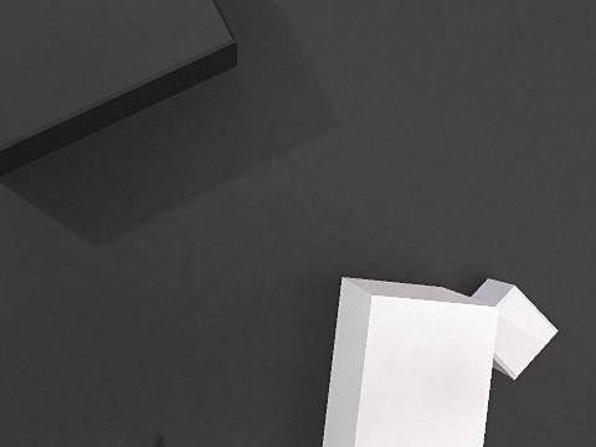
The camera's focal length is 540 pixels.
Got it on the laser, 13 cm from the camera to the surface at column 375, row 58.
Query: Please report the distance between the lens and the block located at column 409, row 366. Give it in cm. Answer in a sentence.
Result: The block located at column 409, row 366 has a depth from the camera of 10.1 cm.
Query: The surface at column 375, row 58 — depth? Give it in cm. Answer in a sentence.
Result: The camera sees the surface at column 375, row 58 at a depth of 13 cm.
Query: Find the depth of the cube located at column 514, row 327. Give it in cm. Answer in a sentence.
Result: The depth of the cube located at column 514, row 327 is 11.9 cm.
